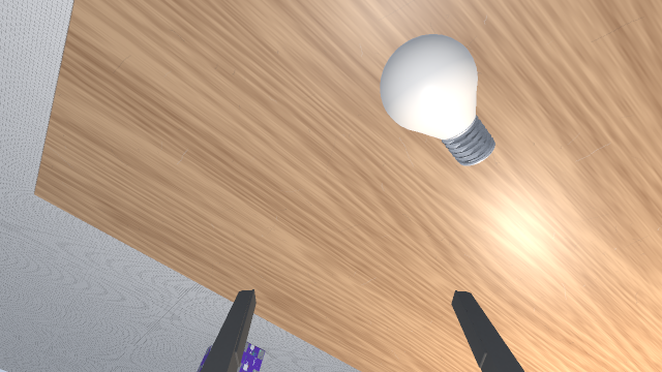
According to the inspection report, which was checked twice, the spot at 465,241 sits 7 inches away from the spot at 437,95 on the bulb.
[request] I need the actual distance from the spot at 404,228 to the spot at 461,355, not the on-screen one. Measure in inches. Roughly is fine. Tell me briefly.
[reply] Straight line: 10 inches.
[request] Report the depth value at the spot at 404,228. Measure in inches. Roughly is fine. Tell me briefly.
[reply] Depth: 11 inches.
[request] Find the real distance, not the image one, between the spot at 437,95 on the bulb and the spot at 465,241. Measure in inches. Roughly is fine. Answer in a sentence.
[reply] The stated value is 7 inches.
